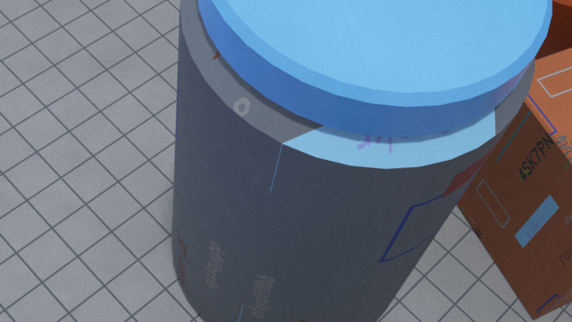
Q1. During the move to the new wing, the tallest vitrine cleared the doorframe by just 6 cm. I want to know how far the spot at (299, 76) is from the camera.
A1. 15.5 cm

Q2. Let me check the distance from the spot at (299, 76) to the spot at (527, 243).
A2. 16.6 cm

